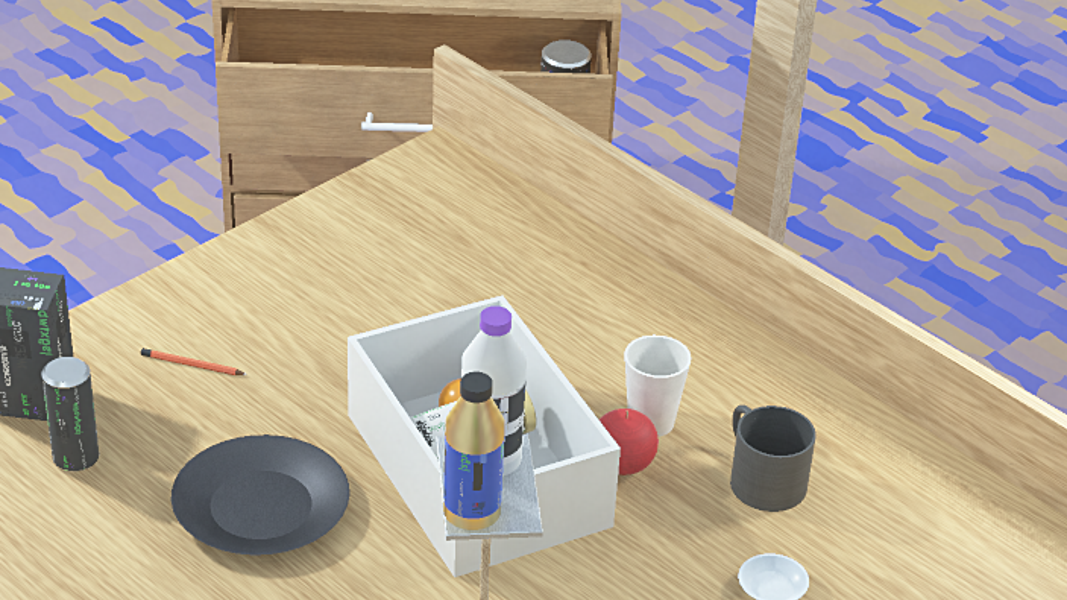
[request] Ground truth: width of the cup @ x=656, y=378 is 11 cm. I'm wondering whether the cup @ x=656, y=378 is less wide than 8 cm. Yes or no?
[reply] no
